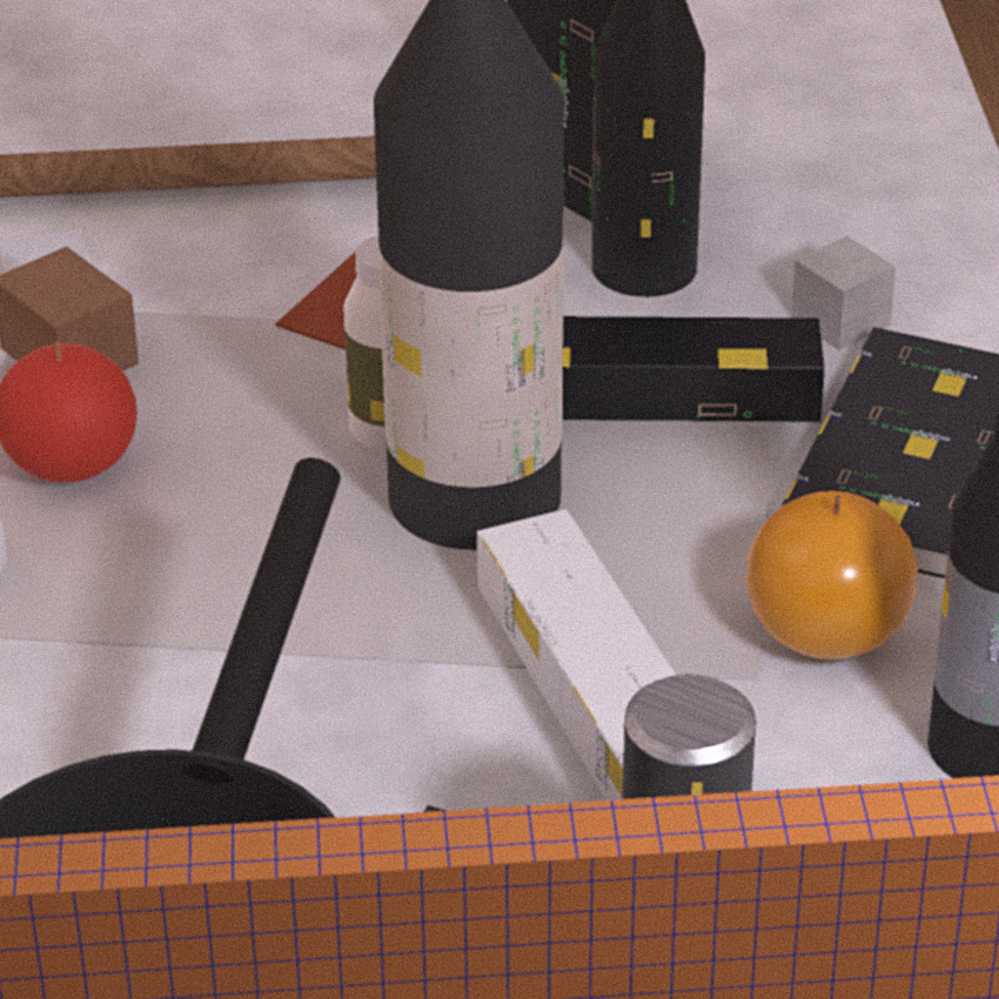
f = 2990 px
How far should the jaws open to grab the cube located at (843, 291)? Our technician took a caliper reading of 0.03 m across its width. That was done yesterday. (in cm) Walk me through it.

Physical size = 3.0 cm (given)
Answer: 3.0 cm
